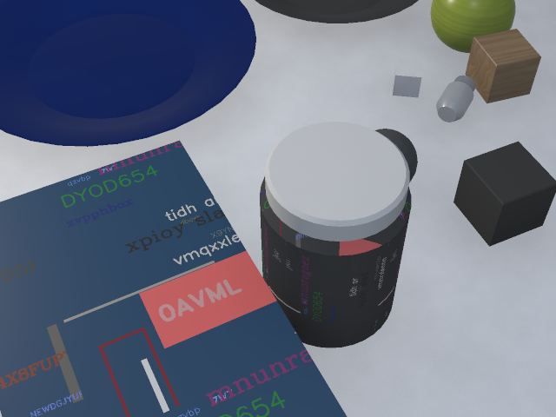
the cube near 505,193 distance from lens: 451 mm
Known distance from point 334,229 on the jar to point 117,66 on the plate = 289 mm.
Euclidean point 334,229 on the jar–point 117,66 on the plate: 289 mm
